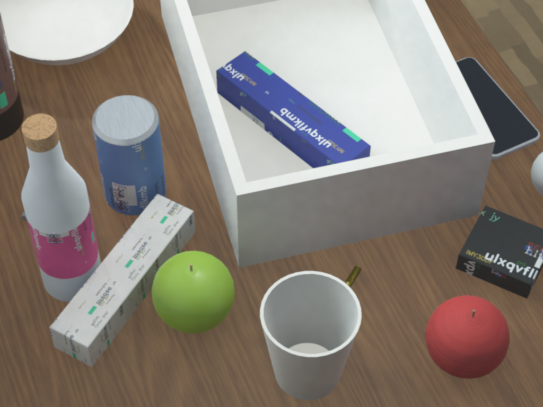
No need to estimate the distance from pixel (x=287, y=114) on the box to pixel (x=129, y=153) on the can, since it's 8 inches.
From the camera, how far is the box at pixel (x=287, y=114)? 52.1 inches
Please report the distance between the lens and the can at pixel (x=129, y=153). 47.4 inches
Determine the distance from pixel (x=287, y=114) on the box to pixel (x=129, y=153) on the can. 8 inches
